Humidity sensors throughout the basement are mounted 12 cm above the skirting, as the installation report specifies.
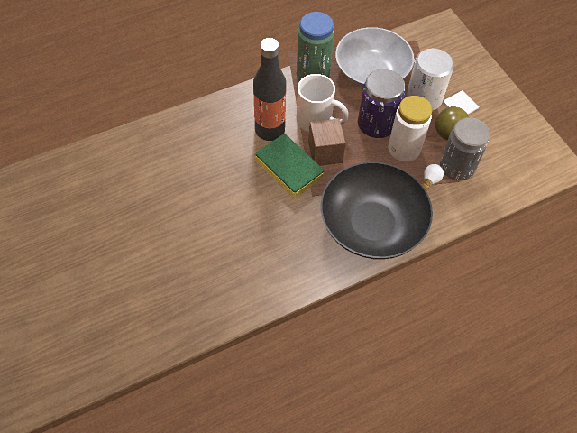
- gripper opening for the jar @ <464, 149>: 7 cm
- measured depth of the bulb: 126 cm
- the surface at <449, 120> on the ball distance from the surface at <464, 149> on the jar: 10 cm
